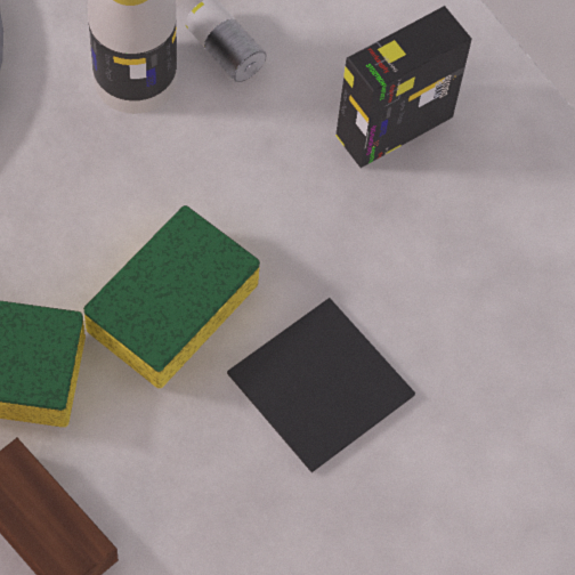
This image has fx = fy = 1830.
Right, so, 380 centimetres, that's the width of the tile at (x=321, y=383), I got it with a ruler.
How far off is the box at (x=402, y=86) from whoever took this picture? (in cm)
104.3 centimetres

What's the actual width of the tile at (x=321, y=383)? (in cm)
380 centimetres can't be right. It looks like about 7.5 centimetres.

